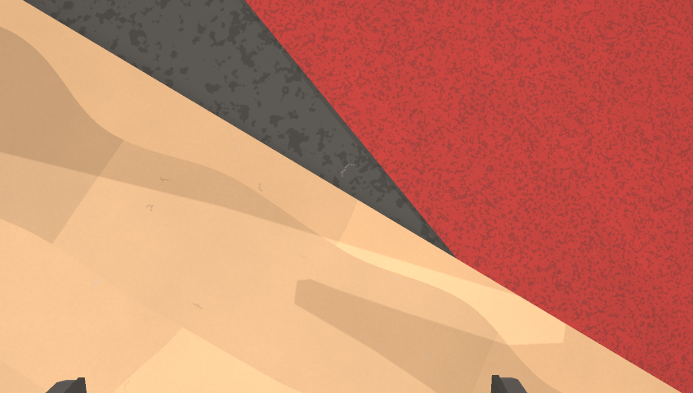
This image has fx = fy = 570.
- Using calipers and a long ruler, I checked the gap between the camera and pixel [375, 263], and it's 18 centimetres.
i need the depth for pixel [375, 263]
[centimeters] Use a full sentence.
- Pixel [375, 263] has a depth from the camera of 18 centimetres.
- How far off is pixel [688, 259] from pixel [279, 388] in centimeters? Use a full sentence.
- Pixel [279, 388] and pixel [688, 259] are 98 centimetres apart.
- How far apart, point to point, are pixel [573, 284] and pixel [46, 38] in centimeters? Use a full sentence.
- The vector from pixel [573, 284] to pixel [46, 38] has a length of 90.3 centimetres.
